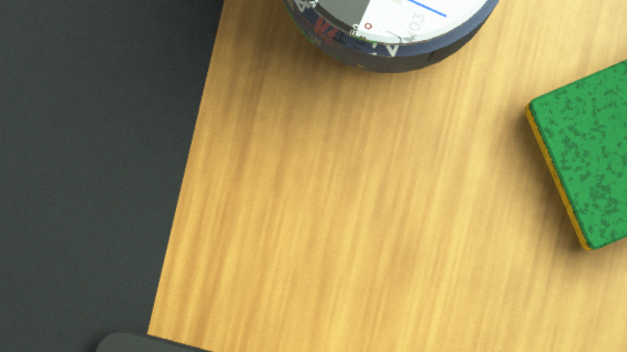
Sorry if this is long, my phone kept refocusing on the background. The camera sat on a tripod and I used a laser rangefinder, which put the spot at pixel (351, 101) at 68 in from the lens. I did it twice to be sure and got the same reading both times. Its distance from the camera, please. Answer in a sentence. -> The answer is 68 in.
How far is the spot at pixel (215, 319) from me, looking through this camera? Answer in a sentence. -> It's 67.9 in away.
